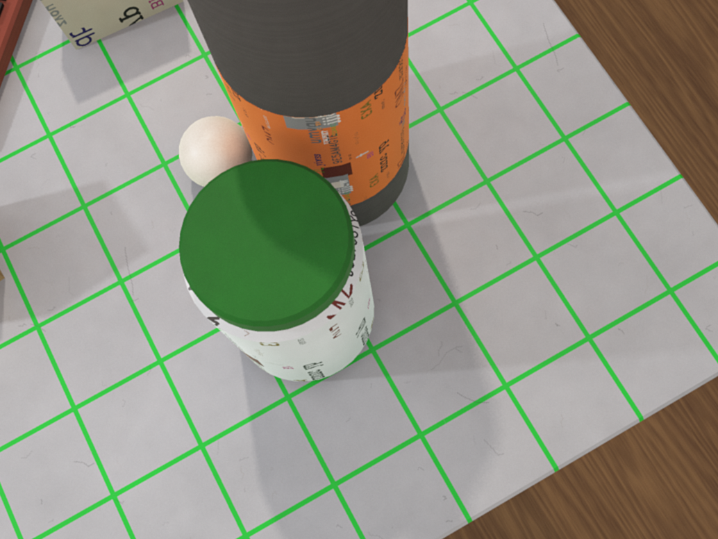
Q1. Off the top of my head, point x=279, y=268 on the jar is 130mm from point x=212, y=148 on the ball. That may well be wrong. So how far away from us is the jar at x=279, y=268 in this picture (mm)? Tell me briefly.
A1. The jar at x=279, y=268 sits 362mm from the camera.

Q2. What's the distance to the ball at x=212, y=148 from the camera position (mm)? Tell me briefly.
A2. The ball at x=212, y=148 is at a depth of 490mm.

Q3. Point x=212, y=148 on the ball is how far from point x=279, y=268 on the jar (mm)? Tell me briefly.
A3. The Euclidean distance from point x=279, y=268 on the jar to point x=212, y=148 on the ball measures 153mm.

